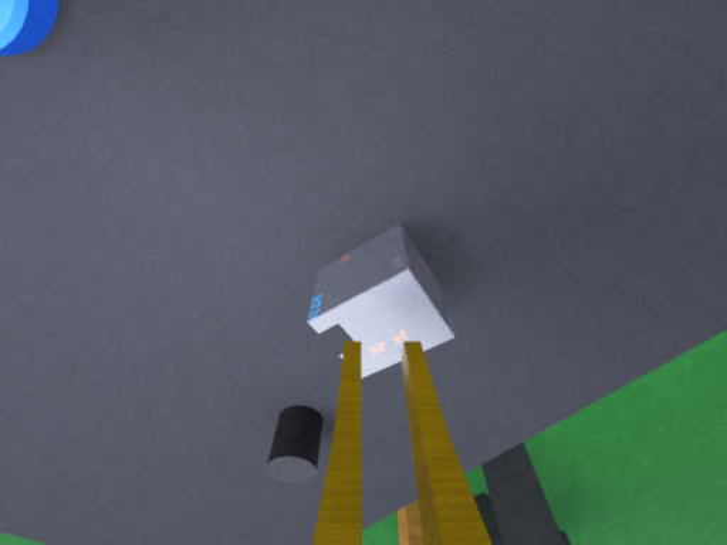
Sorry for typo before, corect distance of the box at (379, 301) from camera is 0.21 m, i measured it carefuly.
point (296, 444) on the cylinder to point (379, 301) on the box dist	0.204 m
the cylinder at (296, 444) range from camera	0.329 m
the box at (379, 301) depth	0.21 m
